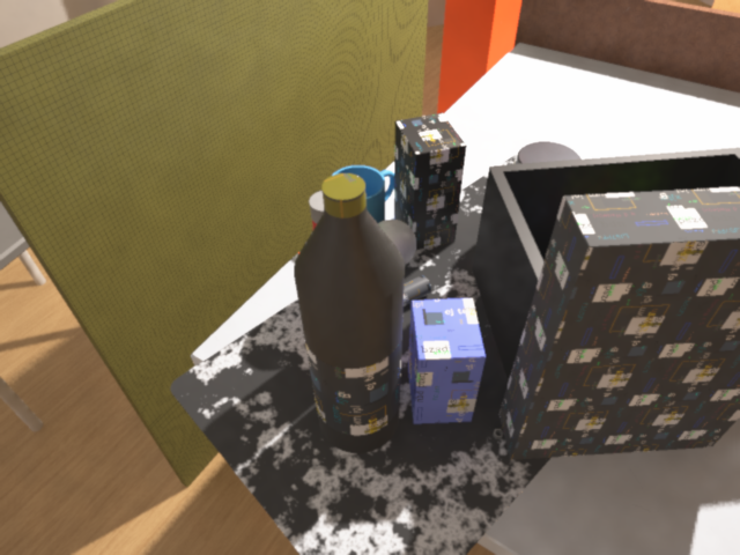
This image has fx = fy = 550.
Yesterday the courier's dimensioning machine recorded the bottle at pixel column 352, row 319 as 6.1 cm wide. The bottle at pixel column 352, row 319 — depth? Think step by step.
Physical size ≈ 6.1 cm (as stated)
Opposite edges: (301, 313), (402, 313)
Size in the image = 402 − 301 = 101 px
Distance from the camera = focal length × physical size / size in the image = 550 × 6.1 / 101 = 33.2 cm
